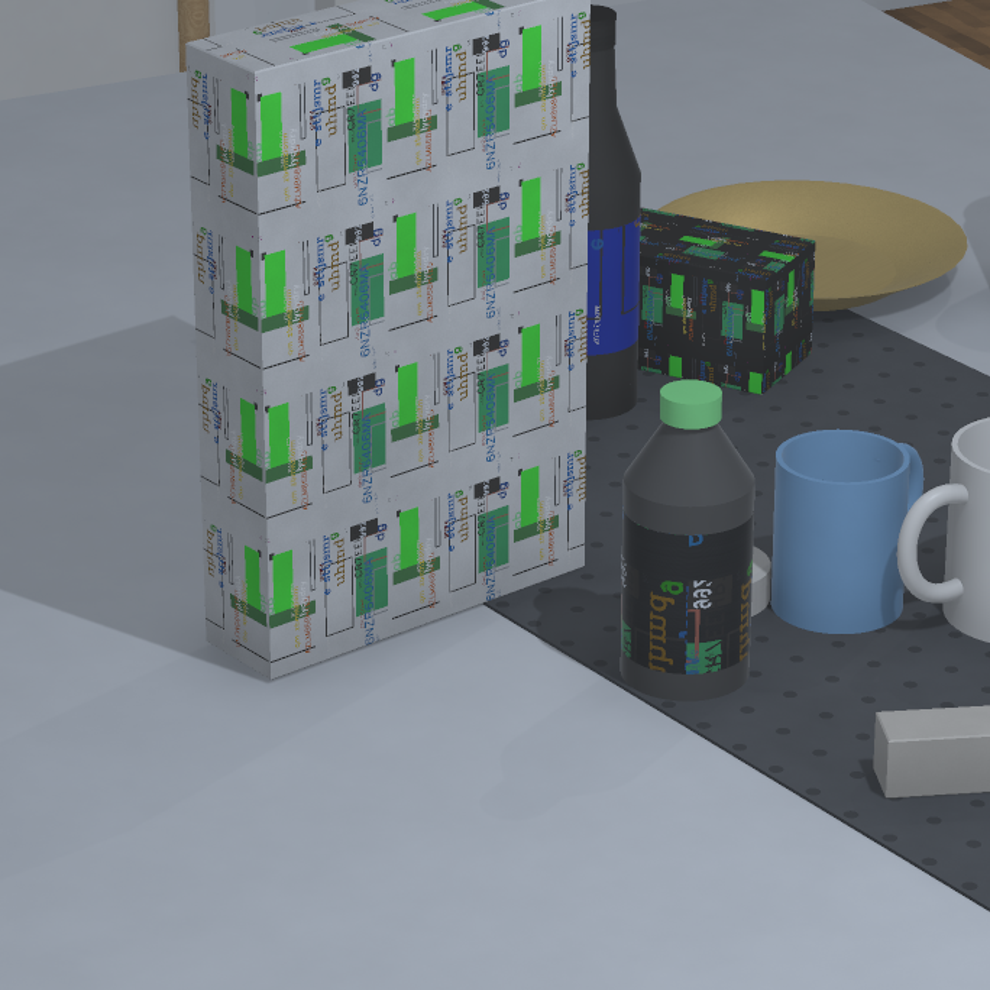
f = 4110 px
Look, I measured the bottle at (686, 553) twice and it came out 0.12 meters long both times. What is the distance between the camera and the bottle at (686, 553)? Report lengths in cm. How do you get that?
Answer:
Actual span ≈ 12.0 cm (your figure)
Opposite edges: (683, 699), (691, 379)
Apparent span = sqrt((691 - 683)^2 + (699 - 379)^2) = 320 px
Distance = focal length * actual span / apparent span = 4110 * 12.0 / 320 = 154.1 cm
